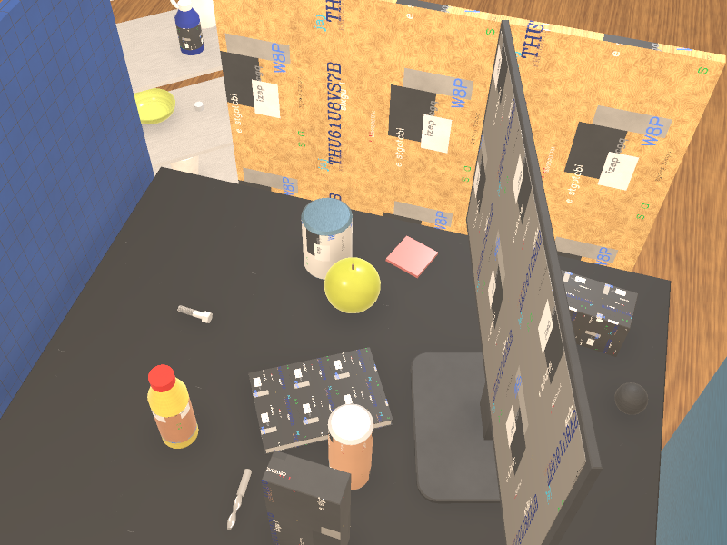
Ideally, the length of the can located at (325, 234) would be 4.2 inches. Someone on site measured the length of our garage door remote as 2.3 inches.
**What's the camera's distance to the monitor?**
The monitor sits about 32.3 inches away.

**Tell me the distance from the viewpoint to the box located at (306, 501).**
32.9 inches from the camera.

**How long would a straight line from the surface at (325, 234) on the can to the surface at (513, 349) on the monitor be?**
Approximately 15.8 inches.

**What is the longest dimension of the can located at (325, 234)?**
4.3 inches.

